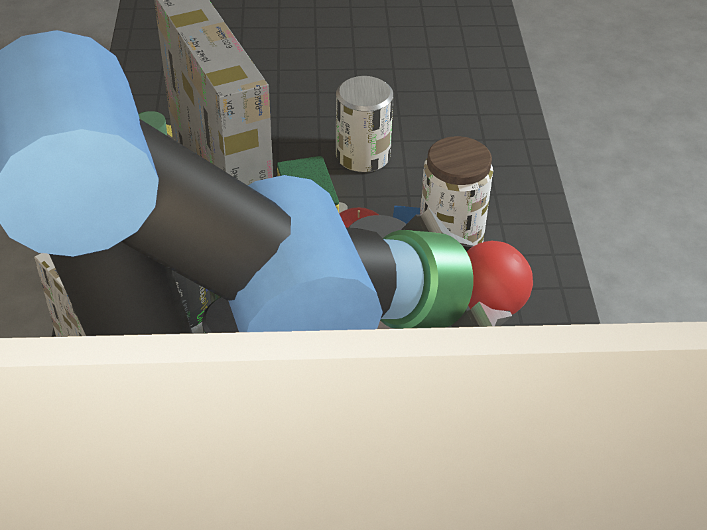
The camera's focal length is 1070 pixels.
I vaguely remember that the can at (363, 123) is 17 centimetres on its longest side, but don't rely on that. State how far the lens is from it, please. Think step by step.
Real span ≈ 12.6 cm
Opposite edges: (364, 76), (364, 172)
Span in the image = 172 - 76 = 96 px
Depth = focal length * real span / span in the image = 1070 * 12.6 / 96 = 140.4 cm
